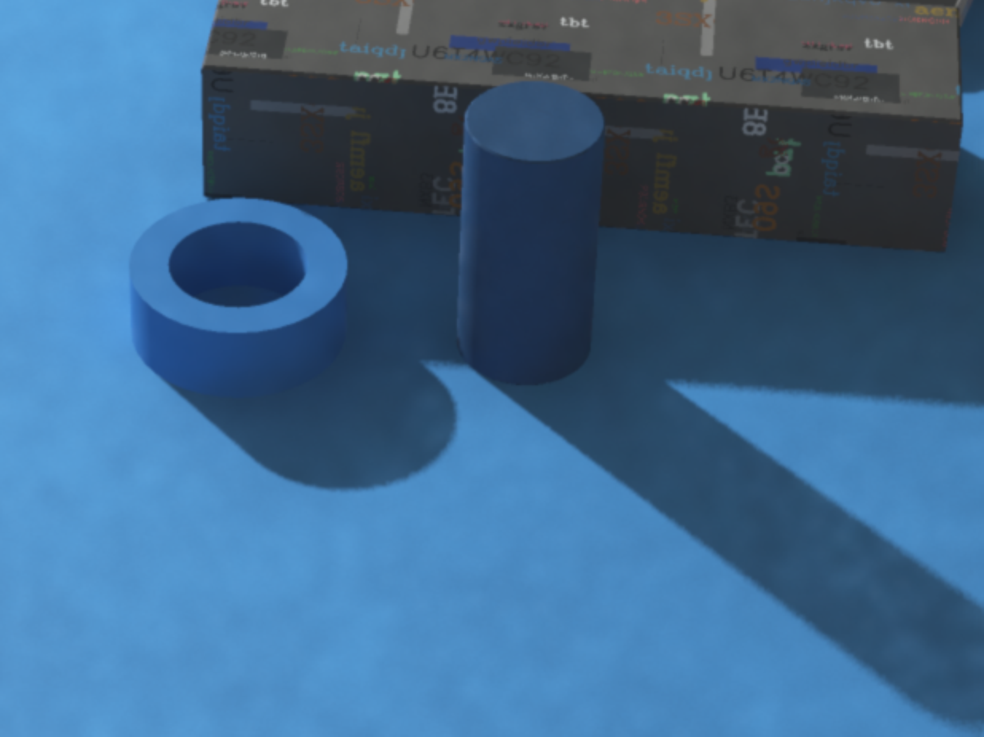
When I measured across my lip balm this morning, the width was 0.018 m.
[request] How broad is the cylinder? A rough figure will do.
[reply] 0.03 m.
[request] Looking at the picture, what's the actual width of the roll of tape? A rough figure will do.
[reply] 0.05 m.
